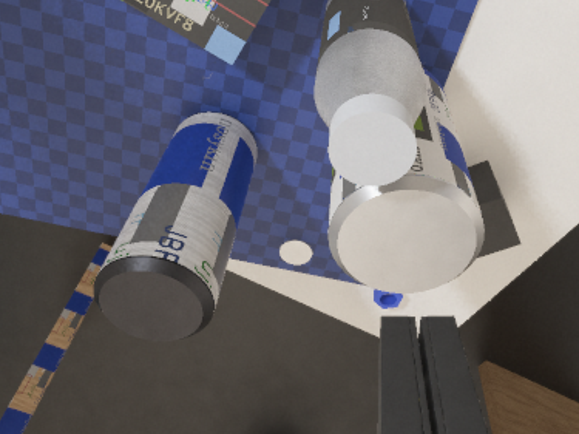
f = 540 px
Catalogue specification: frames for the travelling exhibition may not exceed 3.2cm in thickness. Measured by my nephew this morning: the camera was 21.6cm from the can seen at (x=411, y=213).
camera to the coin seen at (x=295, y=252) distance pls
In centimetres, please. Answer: 40.1cm
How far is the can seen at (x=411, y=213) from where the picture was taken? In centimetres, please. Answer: 21.6cm
